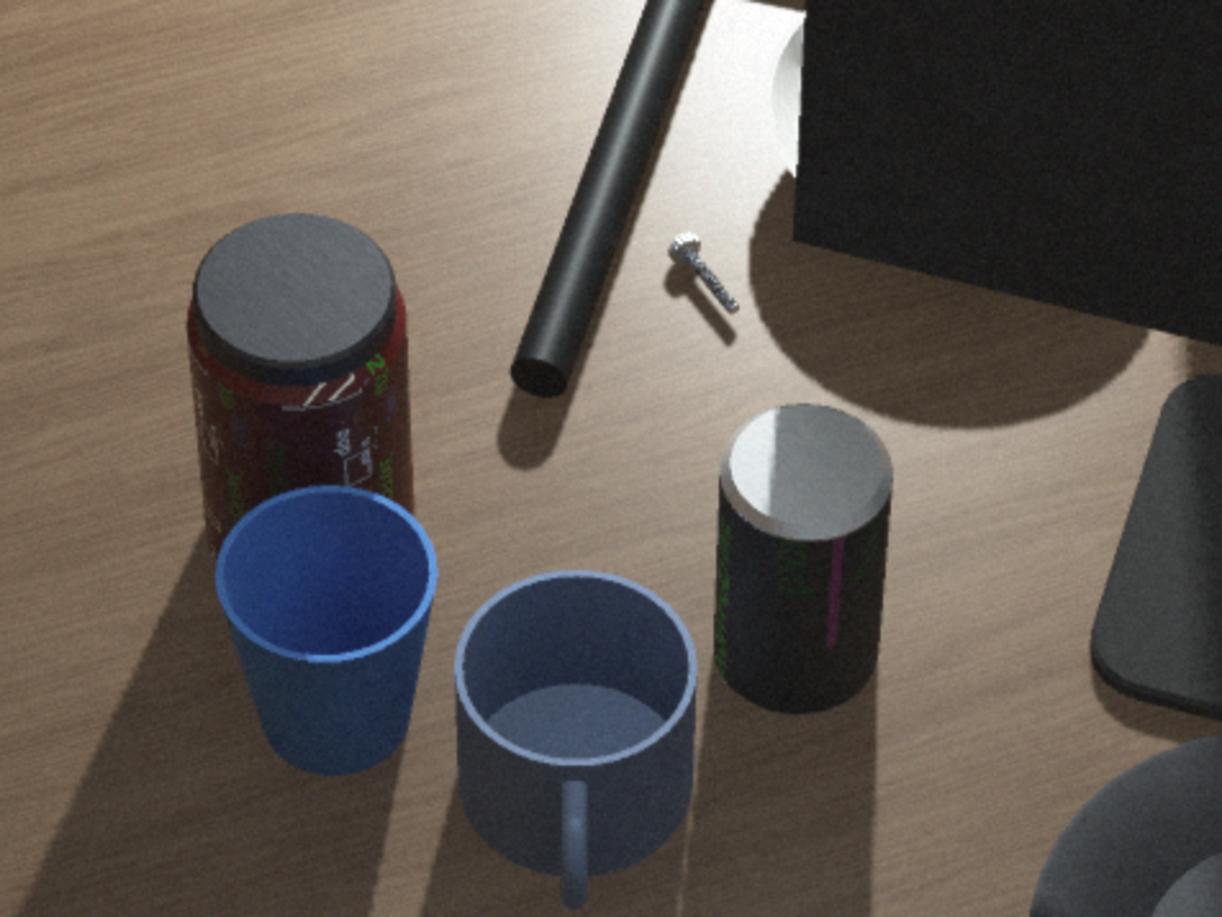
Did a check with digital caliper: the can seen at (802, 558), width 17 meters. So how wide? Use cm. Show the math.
17 meters can't be right, so I'll go by the picture.
Depth ~ 195.0 cm
Edge pixels: (716, 555), (885, 562)
Apparent size = sqrt((885 - 716)**2 + (562 - 555)**2) = 169 px
Focal length ~ 5090 px
Physical size = depth * apparent size / focal length = 195.0 * 169 / 5090 = 6.5 cm
